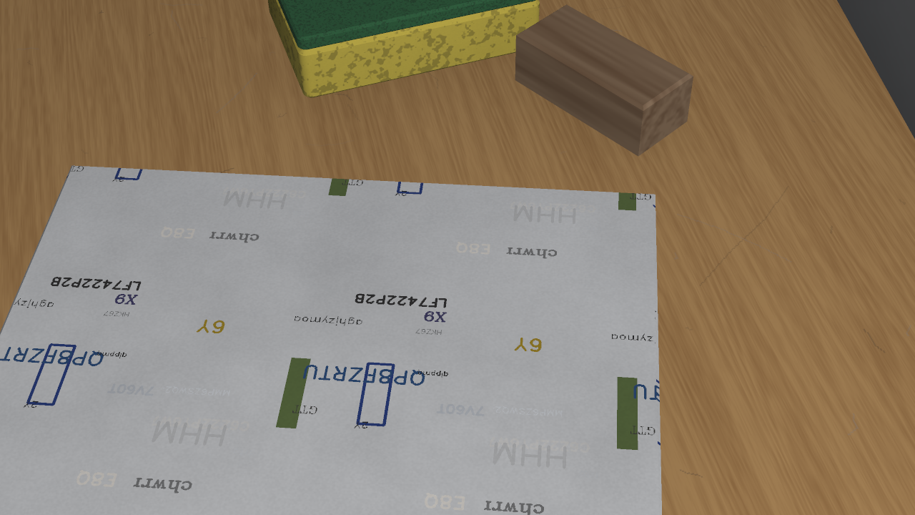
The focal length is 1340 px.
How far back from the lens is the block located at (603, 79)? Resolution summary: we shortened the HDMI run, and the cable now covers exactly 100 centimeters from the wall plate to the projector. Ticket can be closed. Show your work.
Physical size ≈ 6.9 cm
Endpoints: (523, 30), (680, 125)
Size in the image = √((680 − 523)² + (125 − 30)²) = 184 px
Depth = focal length × physical size / size in the image = 1340 × 6.9 / 184 = 50.2 cm
